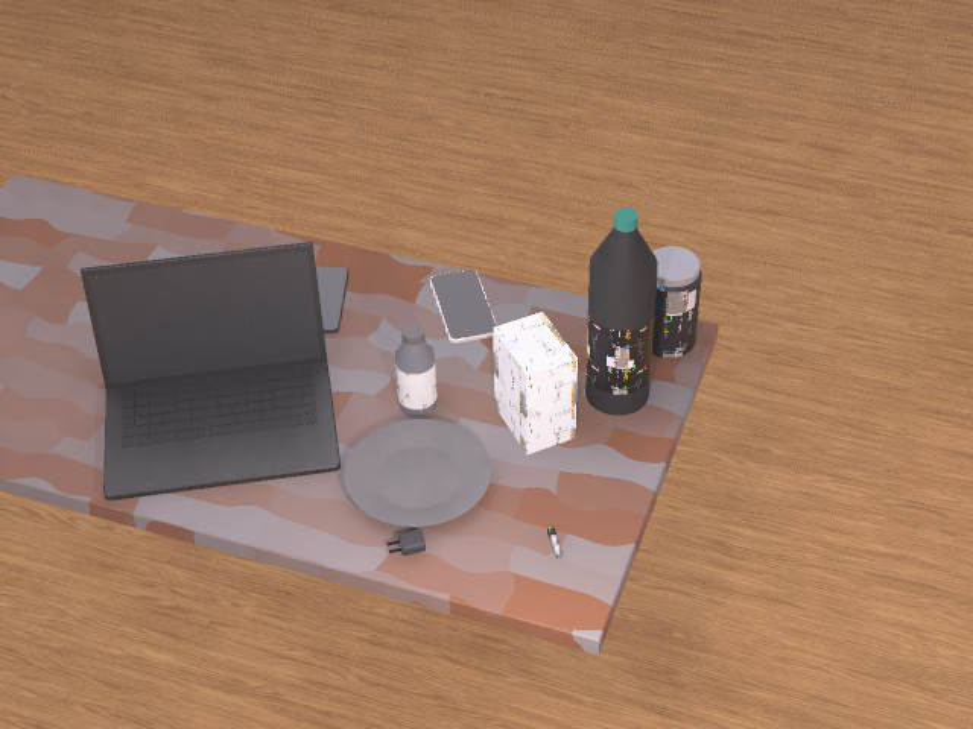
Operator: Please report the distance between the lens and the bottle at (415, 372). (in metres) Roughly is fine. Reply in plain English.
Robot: About 2.1 meters.
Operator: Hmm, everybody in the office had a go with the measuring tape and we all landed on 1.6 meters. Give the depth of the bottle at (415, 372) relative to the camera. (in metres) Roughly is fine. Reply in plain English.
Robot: No need to estimate: it's 1.6 meters.
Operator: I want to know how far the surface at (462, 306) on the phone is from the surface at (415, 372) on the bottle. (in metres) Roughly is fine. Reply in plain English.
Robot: It comes to 0.2 meters.
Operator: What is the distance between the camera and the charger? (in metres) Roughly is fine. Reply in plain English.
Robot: The camera is 1.5 meters from the charger.
